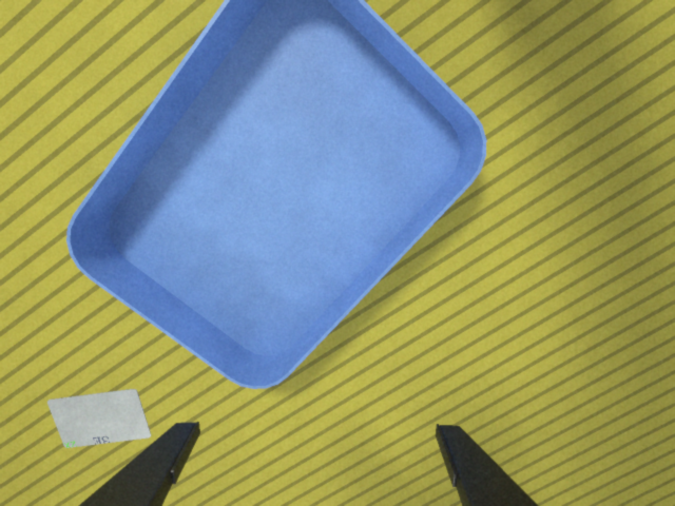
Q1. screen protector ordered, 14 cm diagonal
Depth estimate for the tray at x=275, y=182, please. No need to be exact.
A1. around 29 cm

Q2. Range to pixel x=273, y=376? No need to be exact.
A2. around 29 cm

